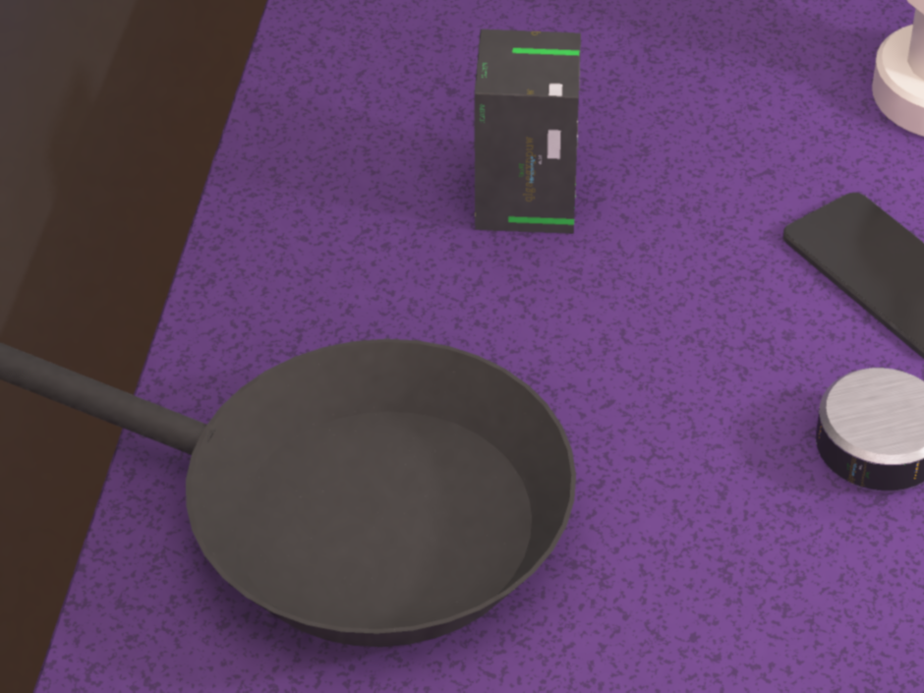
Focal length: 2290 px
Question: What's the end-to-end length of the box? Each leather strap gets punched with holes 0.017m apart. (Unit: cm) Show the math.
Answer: Depth ≈ 162.4 cm
Edge pixels: (521, 231), (528, 30)
Size in pixels = √((528 − 521)² + (231 − 30)²) = 201 px
True size = depth × size in pixels ÷ focal length = 162.4 × 201 ÷ 2290 = 14.3 cm
